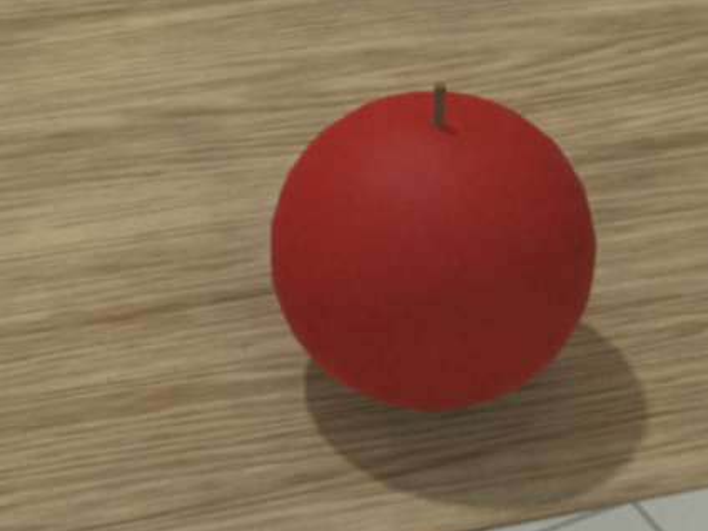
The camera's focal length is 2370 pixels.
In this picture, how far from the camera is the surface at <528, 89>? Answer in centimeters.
64.8 centimetres.

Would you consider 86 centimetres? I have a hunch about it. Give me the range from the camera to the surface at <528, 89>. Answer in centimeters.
64.8 centimetres.

